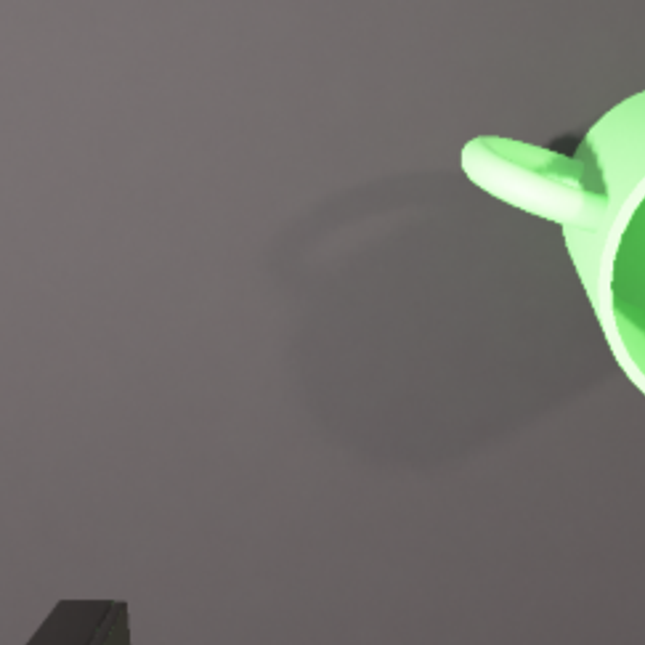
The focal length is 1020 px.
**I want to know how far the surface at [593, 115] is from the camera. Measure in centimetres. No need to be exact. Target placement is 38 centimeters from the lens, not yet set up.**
In camera coordinates, the surface at [593, 115] has a depth of 31 centimeters.

